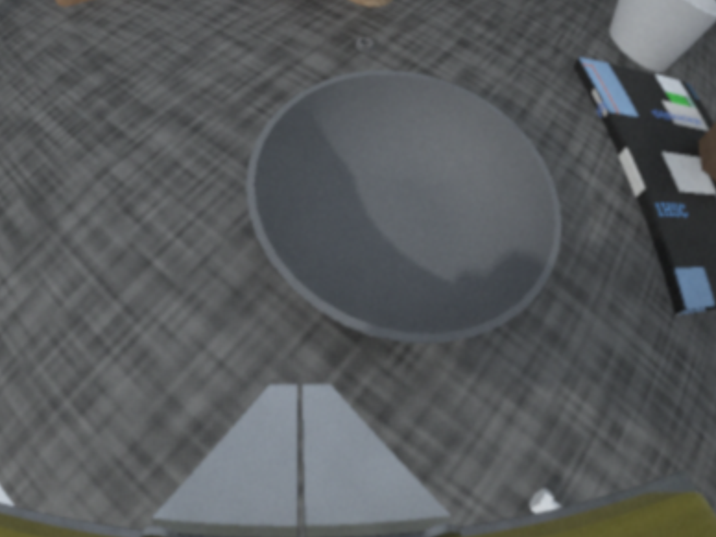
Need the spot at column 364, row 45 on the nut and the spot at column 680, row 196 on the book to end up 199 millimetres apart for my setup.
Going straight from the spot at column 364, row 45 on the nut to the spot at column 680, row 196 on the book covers 223 millimetres.
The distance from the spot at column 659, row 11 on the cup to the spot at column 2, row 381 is 479 millimetres.
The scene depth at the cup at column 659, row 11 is 257 millimetres.
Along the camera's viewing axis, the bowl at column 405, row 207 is 213 millimetres out.
